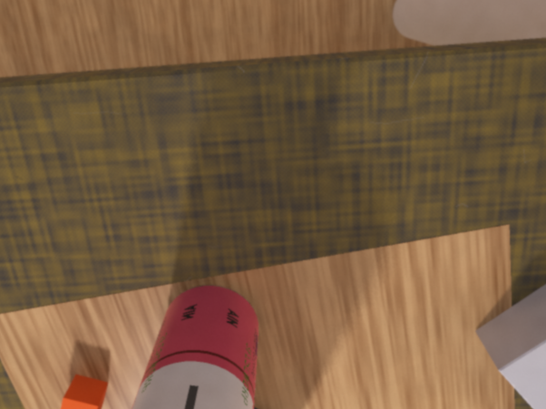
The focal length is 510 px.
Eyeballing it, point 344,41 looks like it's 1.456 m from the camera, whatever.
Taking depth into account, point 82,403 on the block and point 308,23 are 0.784 m apart.
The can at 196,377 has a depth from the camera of 0.212 m.
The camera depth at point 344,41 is 0.931 m.
